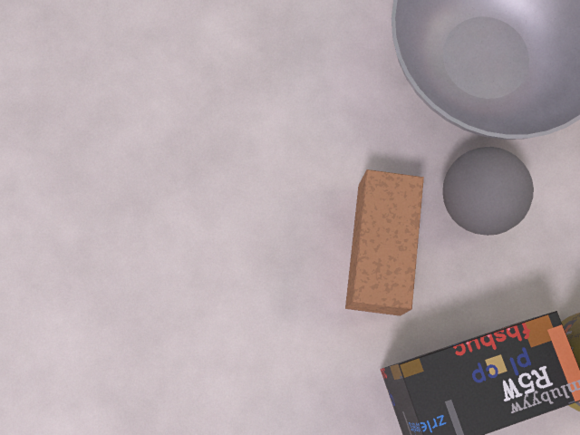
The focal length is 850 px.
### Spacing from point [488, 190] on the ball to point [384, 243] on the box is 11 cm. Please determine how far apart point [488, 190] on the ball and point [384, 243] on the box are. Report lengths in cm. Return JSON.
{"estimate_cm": 11}

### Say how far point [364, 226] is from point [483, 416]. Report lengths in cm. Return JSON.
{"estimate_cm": 20.6}

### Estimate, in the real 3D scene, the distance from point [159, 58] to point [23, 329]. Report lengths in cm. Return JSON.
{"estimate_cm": 31.5}

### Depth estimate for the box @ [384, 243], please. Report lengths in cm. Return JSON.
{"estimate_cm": 81.3}

